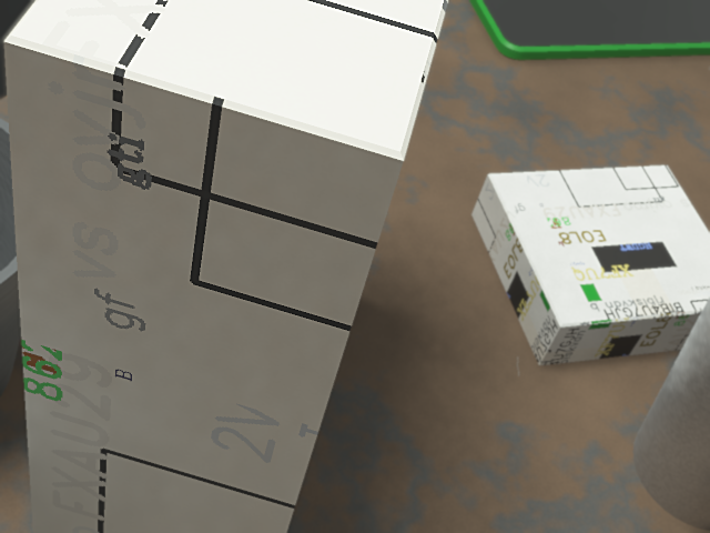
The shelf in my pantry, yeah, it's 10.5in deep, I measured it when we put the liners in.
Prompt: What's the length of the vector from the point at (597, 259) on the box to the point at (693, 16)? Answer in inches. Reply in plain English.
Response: The direct distance between the point at (597, 259) on the box and the point at (693, 16) works out to 9.1in.

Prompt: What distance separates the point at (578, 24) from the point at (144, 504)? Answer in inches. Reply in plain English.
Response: A straight line from the point at (578, 24) to the point at (144, 504) would be 15.5in long.

